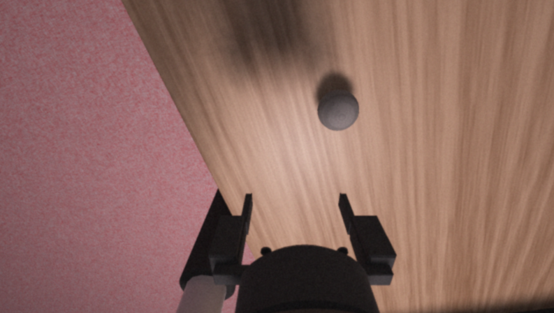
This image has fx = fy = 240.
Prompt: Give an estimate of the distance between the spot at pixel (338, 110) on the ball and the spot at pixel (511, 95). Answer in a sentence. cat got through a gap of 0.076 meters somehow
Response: Measured in 3D, the distance from the spot at pixel (338, 110) on the ball to the spot at pixel (511, 95) is 0.186 meters.

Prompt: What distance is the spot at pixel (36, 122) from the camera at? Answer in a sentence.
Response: The camera sees the spot at pixel (36, 122) at a depth of 1.03 meters.

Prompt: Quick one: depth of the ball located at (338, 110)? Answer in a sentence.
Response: The ball located at (338, 110) sits 0.212 meters from the camera.

